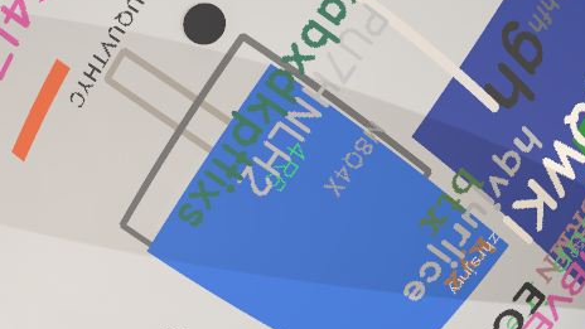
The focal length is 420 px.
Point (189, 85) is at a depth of 8.1 in.
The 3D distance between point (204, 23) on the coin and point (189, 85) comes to 1.3 in.
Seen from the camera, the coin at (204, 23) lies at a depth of 7.8 in.
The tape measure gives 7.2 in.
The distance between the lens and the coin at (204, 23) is 7.2 in.
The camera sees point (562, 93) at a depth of 7.8 in.
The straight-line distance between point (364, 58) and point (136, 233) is 5.6 in.
